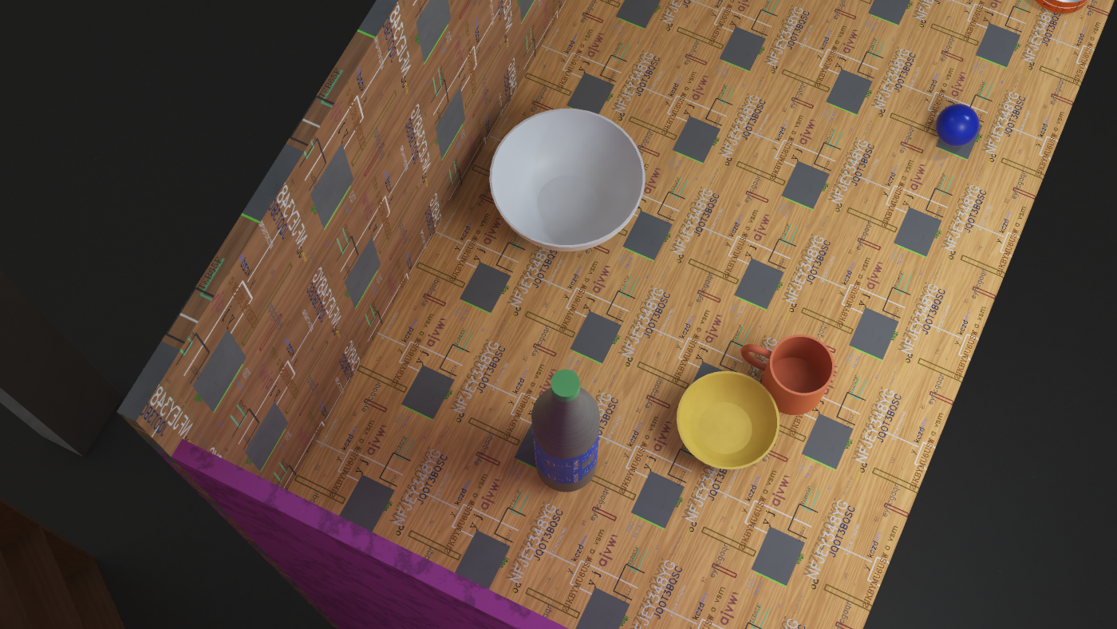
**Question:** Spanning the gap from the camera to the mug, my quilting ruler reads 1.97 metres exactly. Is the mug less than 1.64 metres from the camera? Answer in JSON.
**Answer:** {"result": false}

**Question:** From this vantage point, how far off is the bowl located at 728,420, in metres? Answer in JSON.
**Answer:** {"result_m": 1.94}

